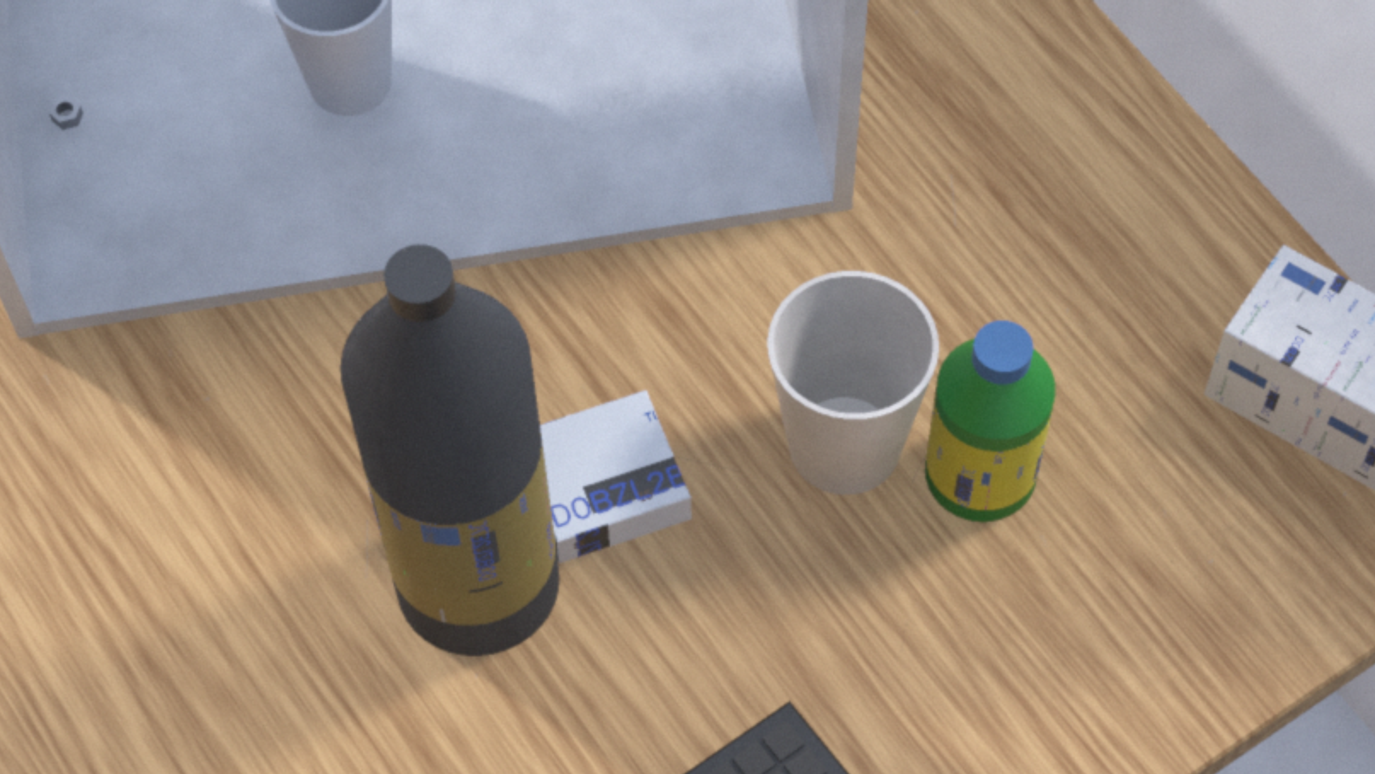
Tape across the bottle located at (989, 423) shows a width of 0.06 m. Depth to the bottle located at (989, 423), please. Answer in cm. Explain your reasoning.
Actual size = 6.0 cm (given)
Opposite edges: (932, 409), (1046, 432)
Size in the image = √((1046 − 932)² + (432 − 409)²) = 116 px
Focal length ≈ 2690 px
Depth = focal length × actual size / size in the image = 2690 × 6.0 / 116 = 139.1 cm
